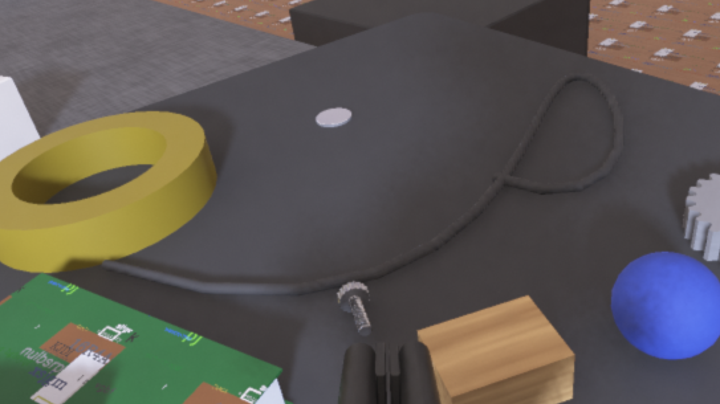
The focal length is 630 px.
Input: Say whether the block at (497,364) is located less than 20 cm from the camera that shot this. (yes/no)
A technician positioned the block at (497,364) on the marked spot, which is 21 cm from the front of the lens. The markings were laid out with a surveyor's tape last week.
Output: no
